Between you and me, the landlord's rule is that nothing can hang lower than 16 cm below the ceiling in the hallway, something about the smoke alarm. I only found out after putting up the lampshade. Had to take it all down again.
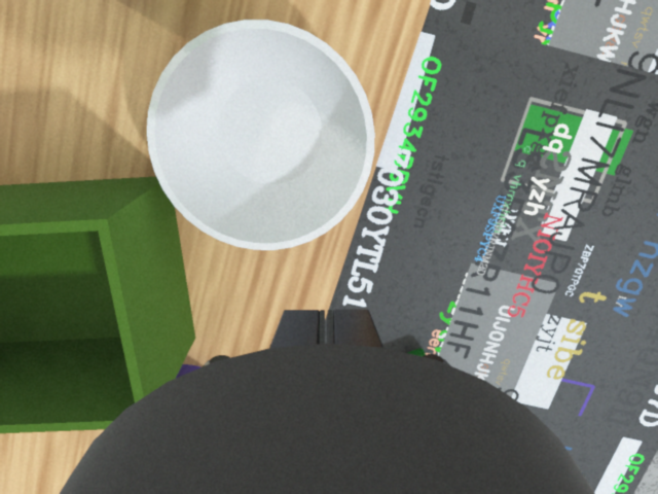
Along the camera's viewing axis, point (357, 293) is 27 cm out.
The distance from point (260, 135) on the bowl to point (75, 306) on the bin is 13 cm.
